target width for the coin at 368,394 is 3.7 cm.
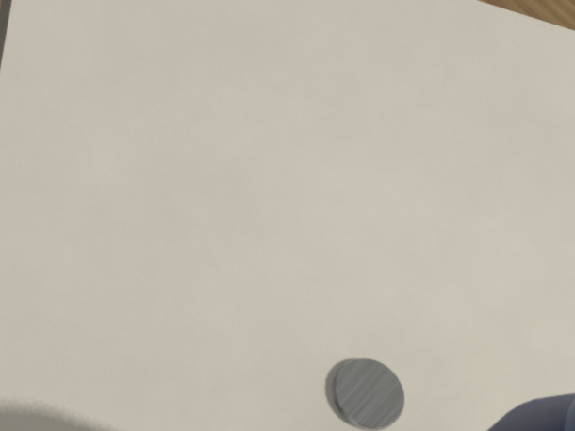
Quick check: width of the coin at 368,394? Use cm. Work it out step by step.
Distance ≈ 64.9 cm
Opposite edges: (341, 368), (394, 420)
Apparent size = √((394 − 341)² + (420 − 368)²) = 74 px
Focal length ≈ 2690 px
True size = distance × apparent size / focal length = 64.9 × 74 / 2690 = 1.8 cm
